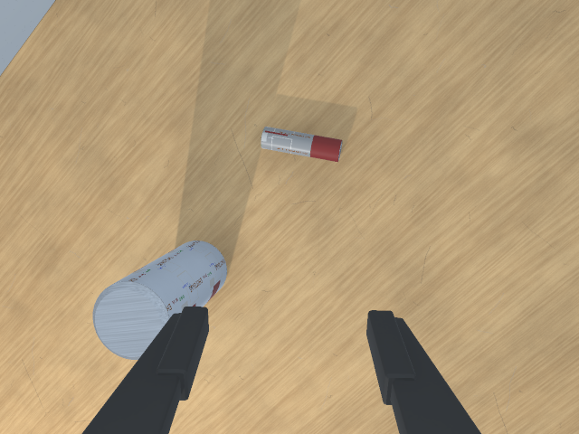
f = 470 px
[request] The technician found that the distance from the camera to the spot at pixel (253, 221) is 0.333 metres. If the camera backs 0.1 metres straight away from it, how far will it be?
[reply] Going by the figure you gave, it's 0.433 metres.
